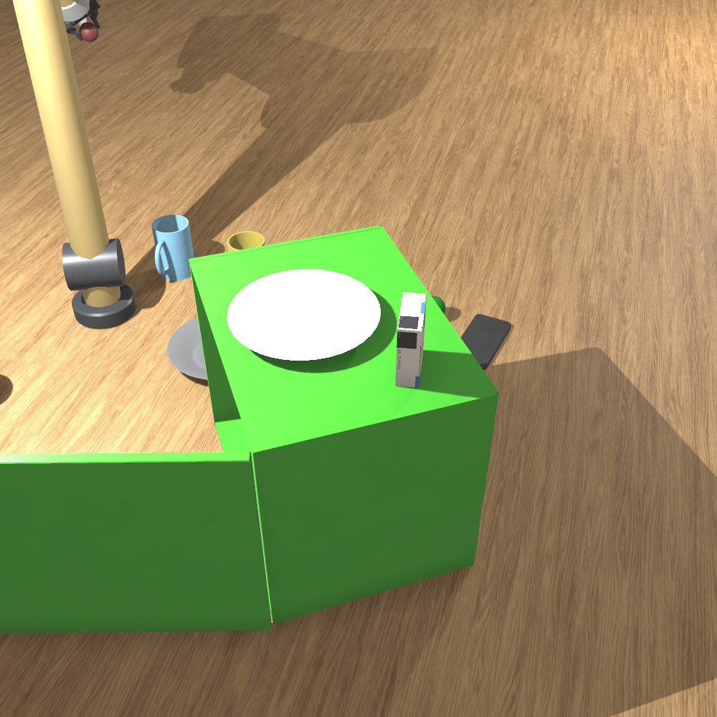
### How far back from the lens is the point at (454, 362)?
About 98 cm

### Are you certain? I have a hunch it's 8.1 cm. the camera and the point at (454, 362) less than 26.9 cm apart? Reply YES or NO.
NO

